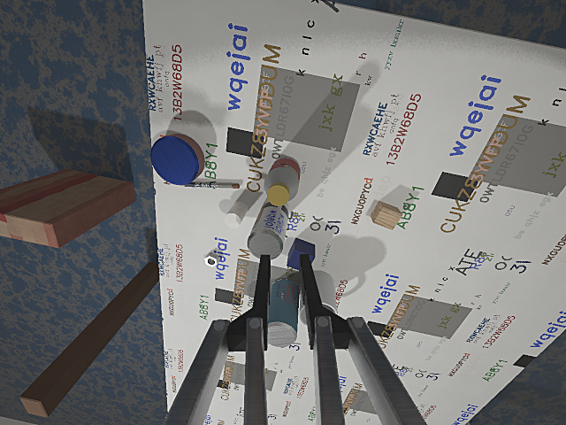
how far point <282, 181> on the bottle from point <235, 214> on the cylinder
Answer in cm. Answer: 13 centimetres.
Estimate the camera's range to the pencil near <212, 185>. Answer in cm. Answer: 45.4 centimetres.
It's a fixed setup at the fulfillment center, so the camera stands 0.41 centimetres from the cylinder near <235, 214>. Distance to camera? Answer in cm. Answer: I think there's been a mix-up: it looks like 42.5 centimetres, not 0.41 centimetres.
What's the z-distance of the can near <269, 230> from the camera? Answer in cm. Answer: 34.2 centimetres.
